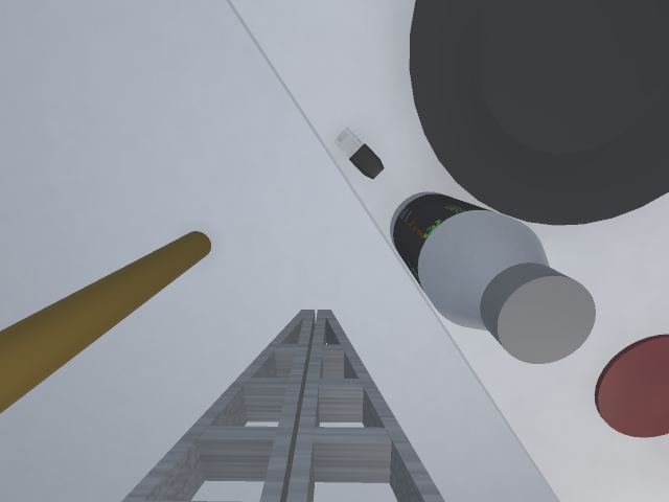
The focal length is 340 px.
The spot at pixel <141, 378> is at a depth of 122.8 centimetres.
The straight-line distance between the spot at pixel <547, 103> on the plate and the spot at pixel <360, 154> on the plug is 12.4 centimetres.
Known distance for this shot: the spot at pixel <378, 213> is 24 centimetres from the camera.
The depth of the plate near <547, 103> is 21.7 centimetres.
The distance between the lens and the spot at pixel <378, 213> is 24 centimetres.
